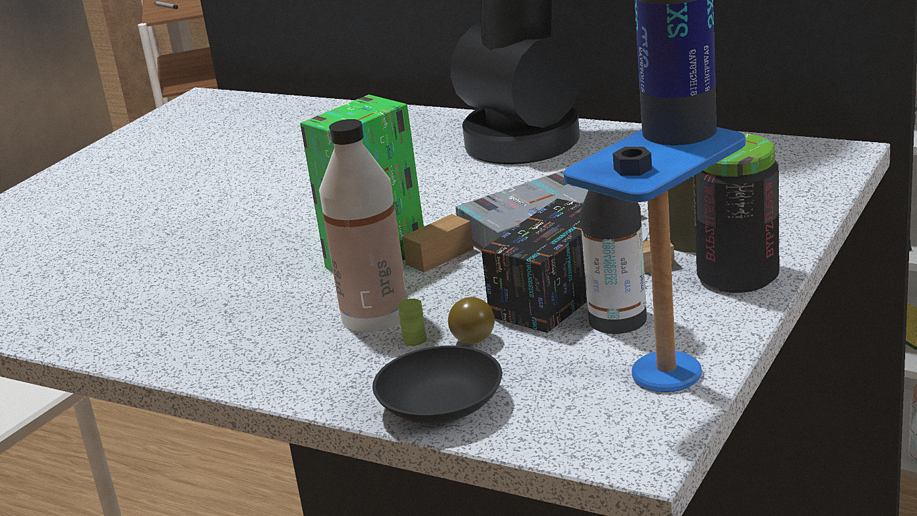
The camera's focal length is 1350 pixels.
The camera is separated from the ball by 121 centimeters.
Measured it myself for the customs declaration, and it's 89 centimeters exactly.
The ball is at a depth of 89 centimeters.
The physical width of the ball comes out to 3 centimeters.
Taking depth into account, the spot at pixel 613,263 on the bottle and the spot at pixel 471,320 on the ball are 10 centimeters apart.
